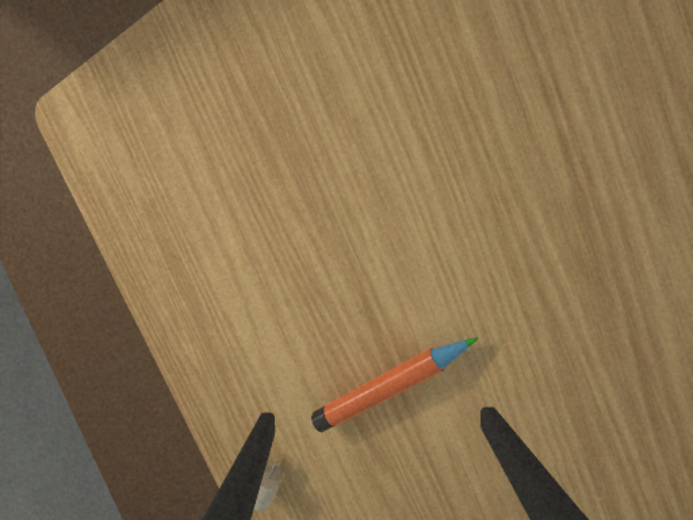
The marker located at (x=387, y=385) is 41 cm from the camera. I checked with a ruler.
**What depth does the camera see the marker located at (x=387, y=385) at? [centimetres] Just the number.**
41

